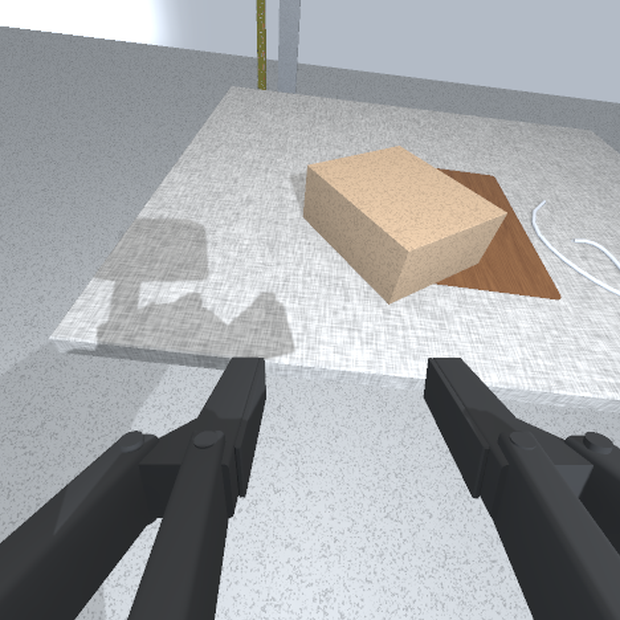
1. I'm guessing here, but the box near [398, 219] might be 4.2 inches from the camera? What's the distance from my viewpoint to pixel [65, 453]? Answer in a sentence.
Measured from the camera, pixel [65, 453] is 42.3 inches away.
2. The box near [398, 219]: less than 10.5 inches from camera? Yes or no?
no
